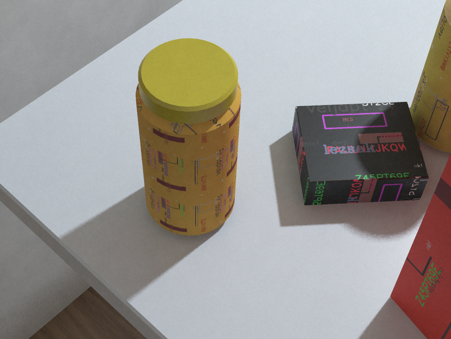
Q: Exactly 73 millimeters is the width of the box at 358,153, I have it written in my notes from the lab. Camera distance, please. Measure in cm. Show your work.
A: Actual size ~ 7.3 cm, as given
Edge pixels: (296, 155), (421, 149)
Size in pixels = sqrt((421 - 296)**2 + (155 - 149)**2) = 125 px
Focal length ~ 770 px
Depth = focal length * actual size / size in pixels = 770 * 7.3 / 125 = 45.0 cm
